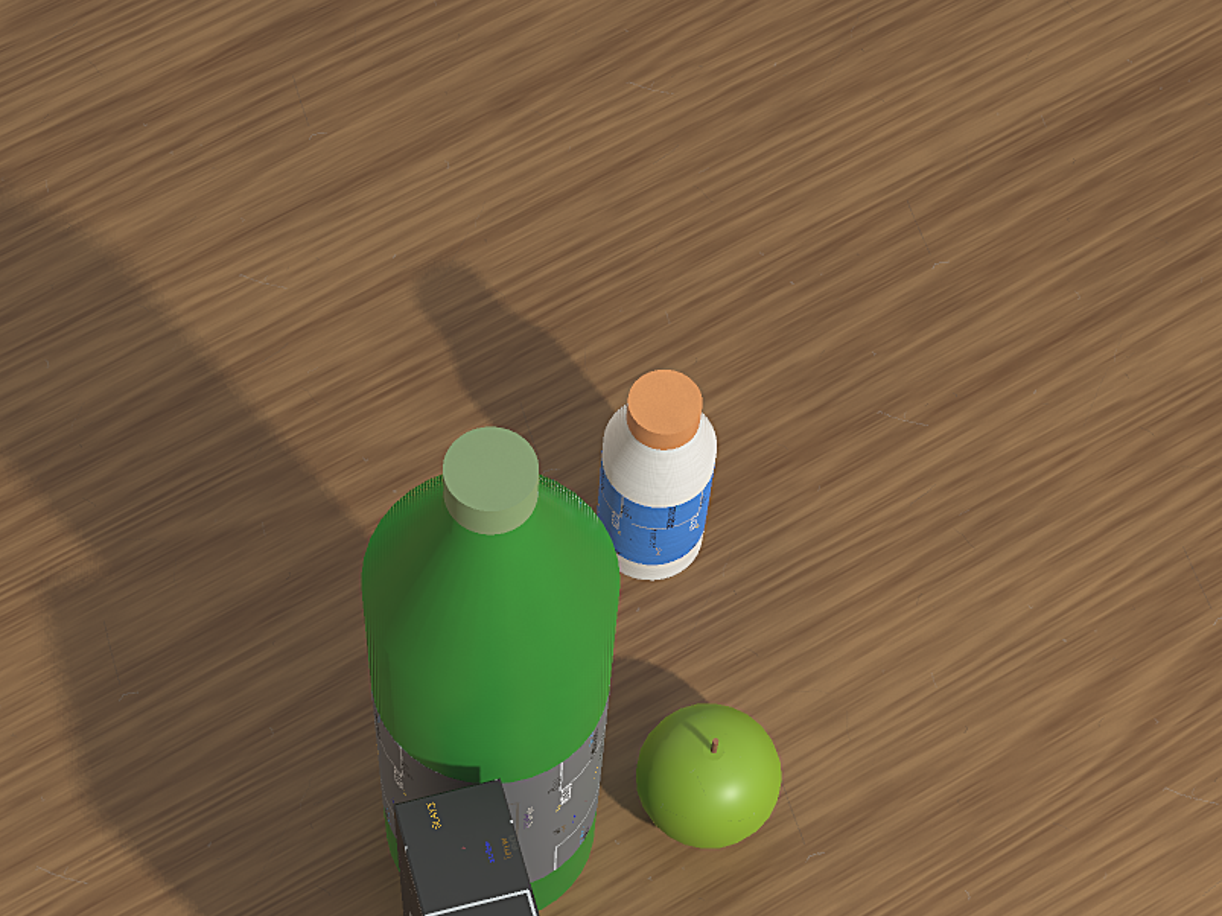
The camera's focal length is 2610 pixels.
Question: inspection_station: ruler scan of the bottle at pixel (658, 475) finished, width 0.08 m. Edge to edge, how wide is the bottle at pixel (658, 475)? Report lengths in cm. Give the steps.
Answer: Actual size = 8.0 cm (from the question)
There's nothing to calculate: the width is 8.0 cm.
